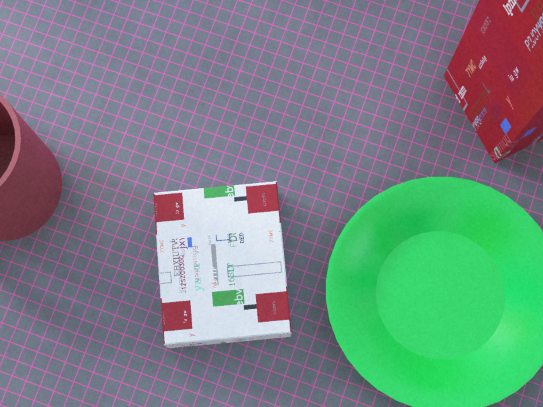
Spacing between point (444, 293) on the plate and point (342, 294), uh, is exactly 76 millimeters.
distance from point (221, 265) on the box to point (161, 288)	45 millimeters
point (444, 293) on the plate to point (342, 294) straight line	76 millimeters
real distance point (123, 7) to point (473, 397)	397 millimeters
